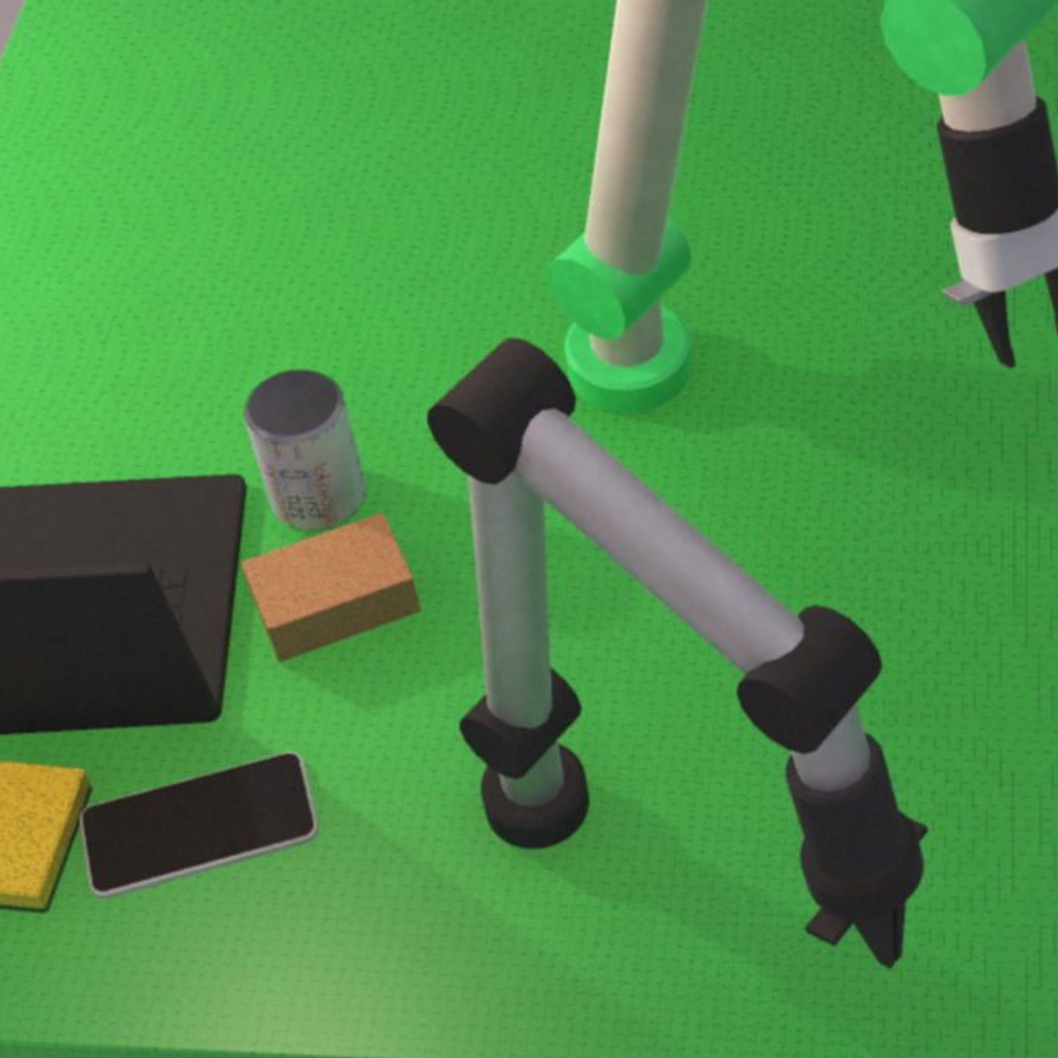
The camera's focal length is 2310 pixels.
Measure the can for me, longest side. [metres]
0.12 m
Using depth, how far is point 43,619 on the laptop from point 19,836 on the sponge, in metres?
0.16 m
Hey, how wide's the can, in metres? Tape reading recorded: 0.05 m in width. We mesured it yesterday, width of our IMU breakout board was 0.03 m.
0.05 m
